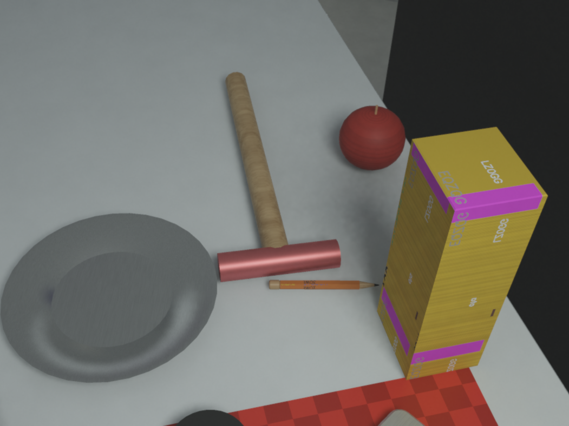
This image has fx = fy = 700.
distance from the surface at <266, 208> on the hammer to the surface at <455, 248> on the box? roughly 24.8 cm
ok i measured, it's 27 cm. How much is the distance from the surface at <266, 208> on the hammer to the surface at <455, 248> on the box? 27 cm
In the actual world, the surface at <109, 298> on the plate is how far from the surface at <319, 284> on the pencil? roughly 20.4 cm
